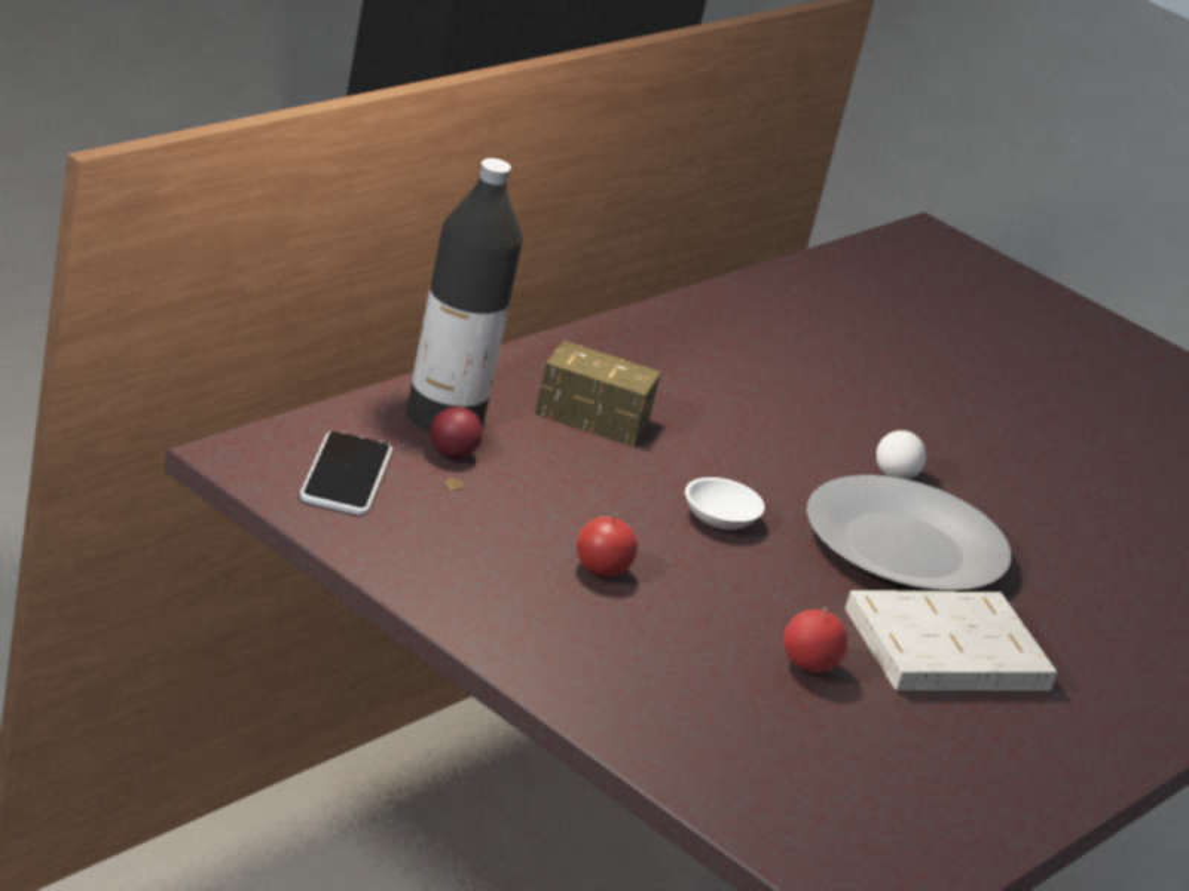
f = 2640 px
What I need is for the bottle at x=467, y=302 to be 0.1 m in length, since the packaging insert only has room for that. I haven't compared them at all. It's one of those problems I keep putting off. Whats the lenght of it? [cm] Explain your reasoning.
Depth ≈ 283.7 cm
Edges: (448, 407), (496, 161)
Size in pixels = √((496 − 448)² + (407 − 161)²) = 251 px
True size = depth × size in pixels / focal length = 283.7 × 251 / 2640 = 27.0 cm
